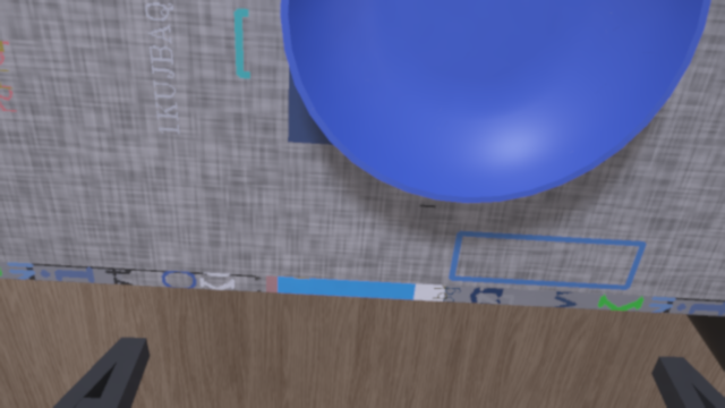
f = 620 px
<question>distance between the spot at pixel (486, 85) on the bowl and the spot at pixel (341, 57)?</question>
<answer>~69 mm</answer>
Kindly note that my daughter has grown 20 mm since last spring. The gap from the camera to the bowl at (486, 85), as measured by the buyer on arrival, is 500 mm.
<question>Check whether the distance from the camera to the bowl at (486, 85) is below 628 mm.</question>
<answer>yes</answer>
